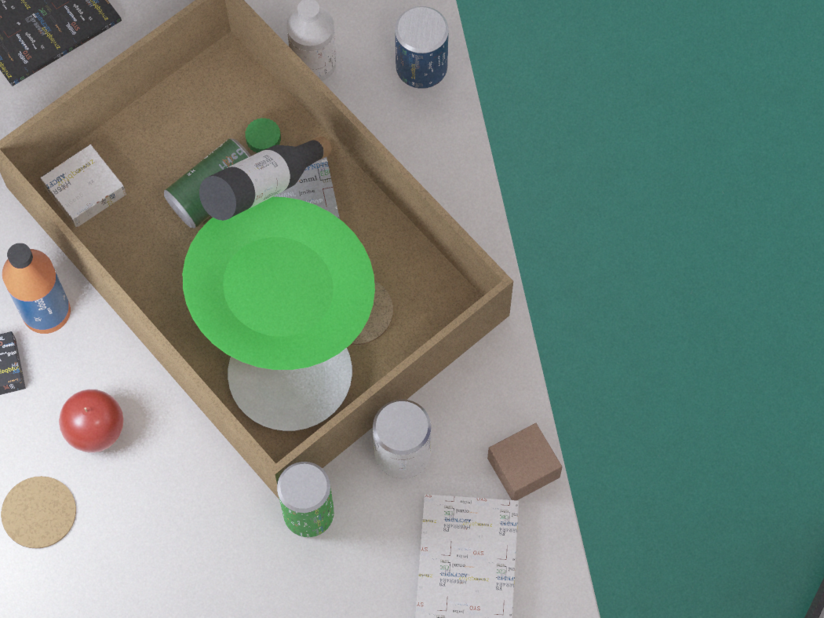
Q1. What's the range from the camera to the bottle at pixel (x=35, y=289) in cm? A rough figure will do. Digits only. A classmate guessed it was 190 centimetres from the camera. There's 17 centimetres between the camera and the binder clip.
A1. 248

